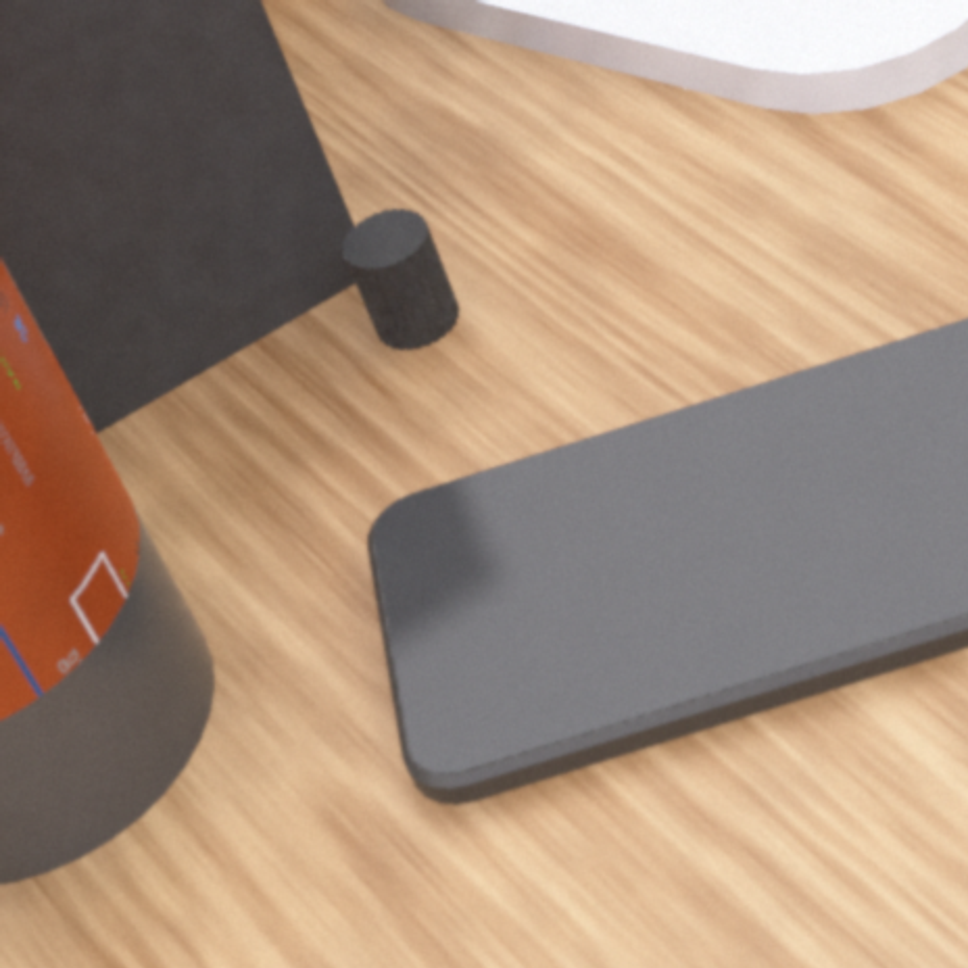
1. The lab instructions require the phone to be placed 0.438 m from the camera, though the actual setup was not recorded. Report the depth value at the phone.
0.511 m.
